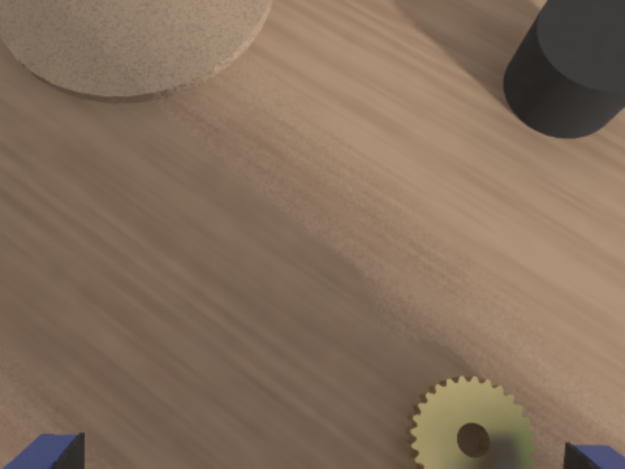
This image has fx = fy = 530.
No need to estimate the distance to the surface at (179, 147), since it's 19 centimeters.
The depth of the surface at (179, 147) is 19 centimeters.
